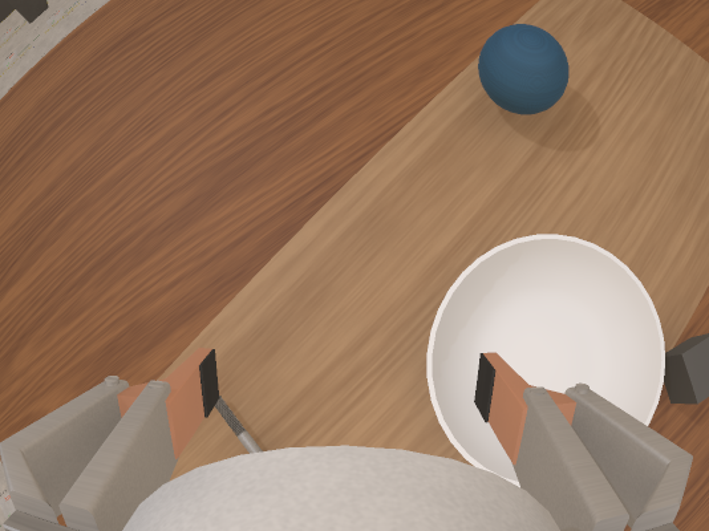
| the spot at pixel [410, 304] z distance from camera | 28 centimetres |
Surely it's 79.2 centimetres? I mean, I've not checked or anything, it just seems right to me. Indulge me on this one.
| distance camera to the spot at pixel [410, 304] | 28 centimetres |
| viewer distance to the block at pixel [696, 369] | 20.7 centimetres |
